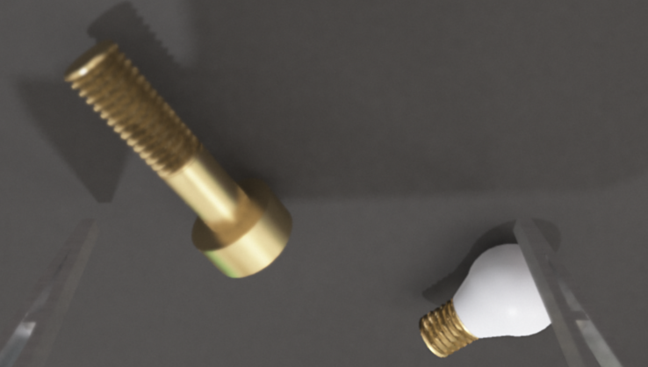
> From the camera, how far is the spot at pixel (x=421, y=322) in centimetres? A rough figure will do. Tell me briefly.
It's 16 centimeters away.
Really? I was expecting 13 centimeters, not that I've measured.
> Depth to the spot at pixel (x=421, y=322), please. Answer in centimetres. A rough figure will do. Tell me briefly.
Looks like 16 centimeters.
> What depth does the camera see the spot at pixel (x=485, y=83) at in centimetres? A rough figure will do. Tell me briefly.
Estimated at 12 centimeters.
